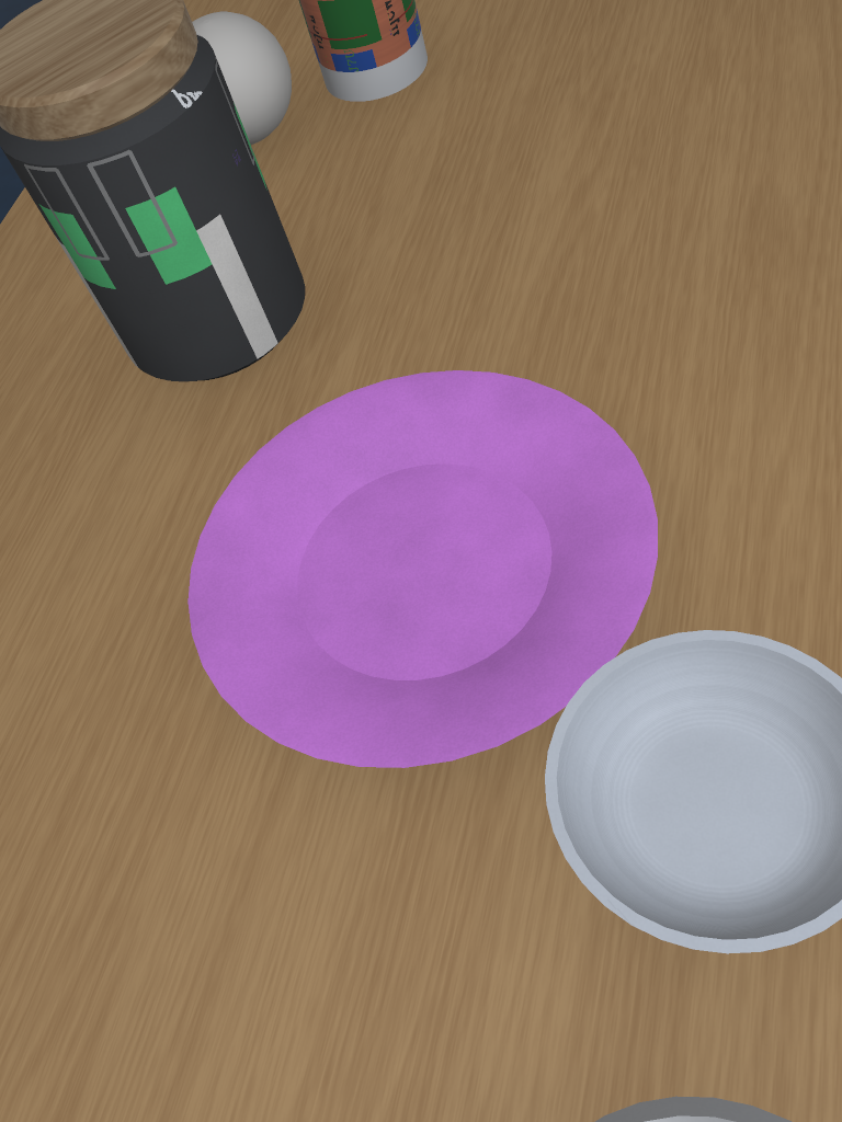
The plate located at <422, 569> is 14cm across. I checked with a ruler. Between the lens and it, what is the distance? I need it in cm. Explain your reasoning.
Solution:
True size ≈ 14.0 cm (given)
Endpoints: (195, 645), (651, 493)
Apparent size = √((651 - 195)² + (645 - 493)²) = 481 px
Focal length ≈ 1060 px
Depth = focal length × true size / apparent size = 1060 × 14.0 / 481 = 30.9 cm
